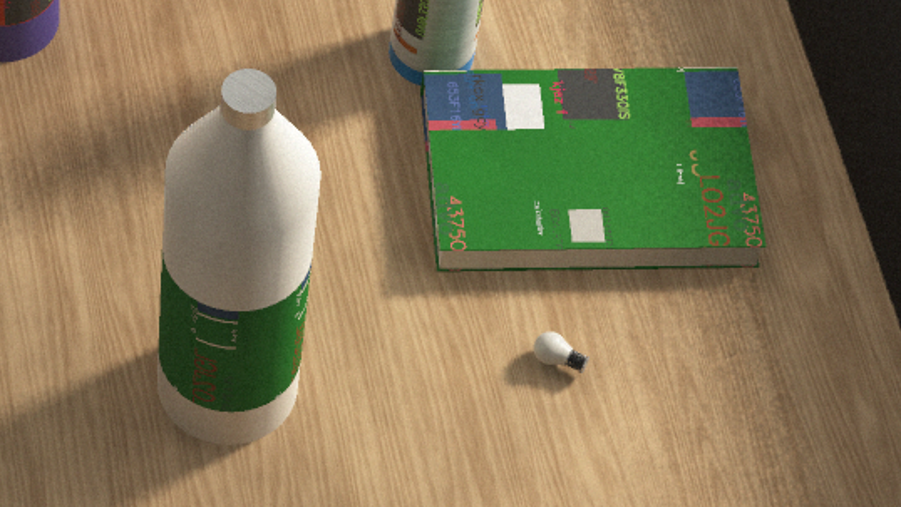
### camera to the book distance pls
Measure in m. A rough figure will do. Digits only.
2.1

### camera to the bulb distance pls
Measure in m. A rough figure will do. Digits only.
2

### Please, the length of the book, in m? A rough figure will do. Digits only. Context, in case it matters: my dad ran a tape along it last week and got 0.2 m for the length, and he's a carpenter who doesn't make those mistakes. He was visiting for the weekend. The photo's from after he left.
0.2

